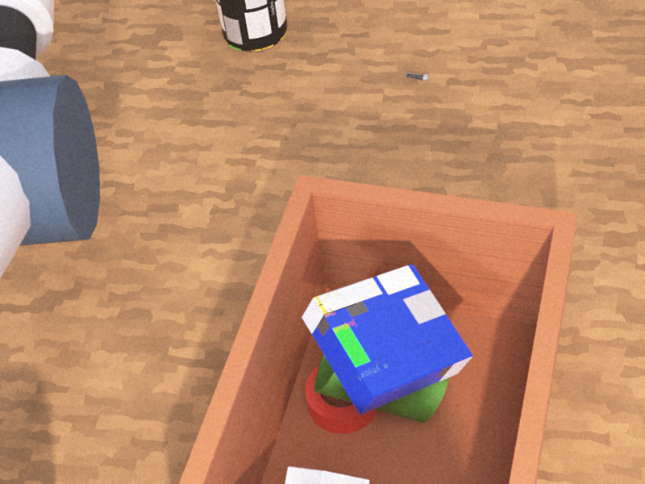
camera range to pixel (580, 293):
830 millimetres
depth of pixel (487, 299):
803 millimetres
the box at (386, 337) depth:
679 millimetres
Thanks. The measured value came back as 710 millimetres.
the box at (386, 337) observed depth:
710 millimetres
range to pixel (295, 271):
784 millimetres
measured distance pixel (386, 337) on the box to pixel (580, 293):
232 millimetres
